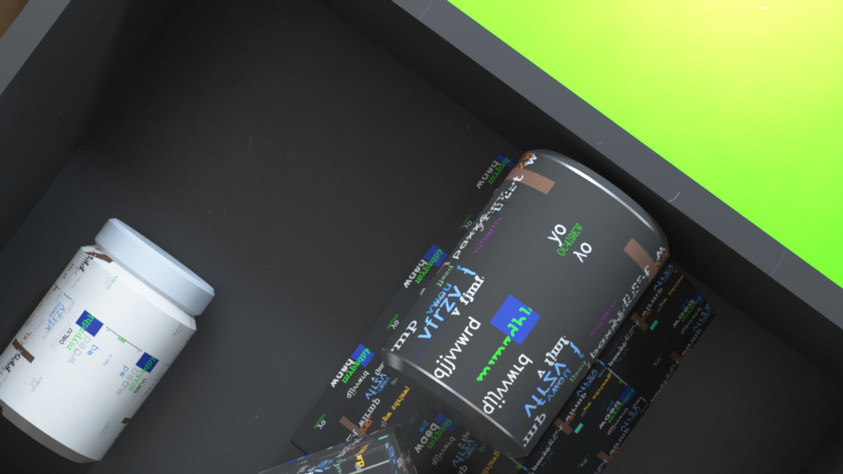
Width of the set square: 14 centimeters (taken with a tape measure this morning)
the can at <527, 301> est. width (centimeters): 7
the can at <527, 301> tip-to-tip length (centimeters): 12
